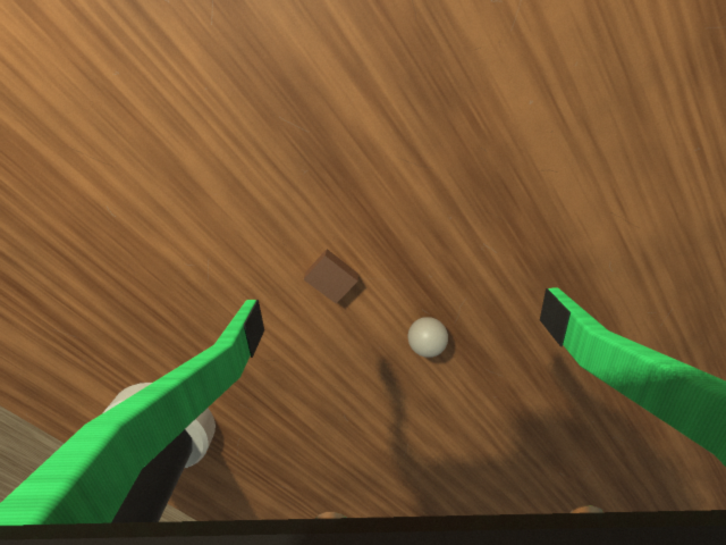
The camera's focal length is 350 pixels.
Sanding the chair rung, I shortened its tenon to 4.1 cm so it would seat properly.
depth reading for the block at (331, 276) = 23.9 cm
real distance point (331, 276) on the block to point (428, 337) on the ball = 7.9 cm
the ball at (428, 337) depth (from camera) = 24.5 cm
